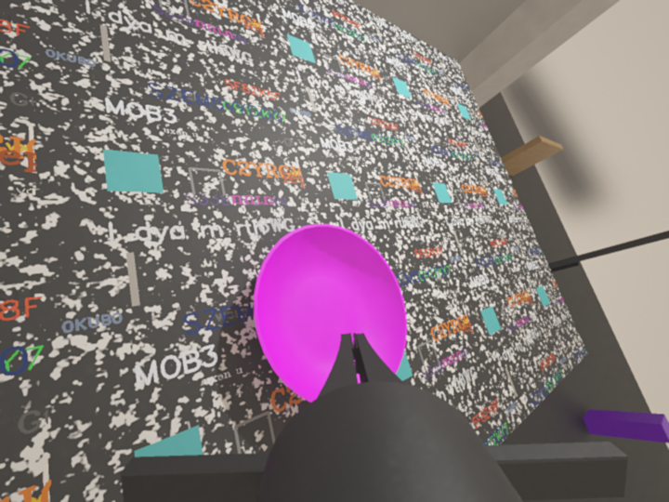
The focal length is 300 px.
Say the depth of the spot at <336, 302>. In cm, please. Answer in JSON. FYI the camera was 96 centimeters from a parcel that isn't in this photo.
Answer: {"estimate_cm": 33.5}
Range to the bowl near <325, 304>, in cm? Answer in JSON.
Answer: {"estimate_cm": 32.6}
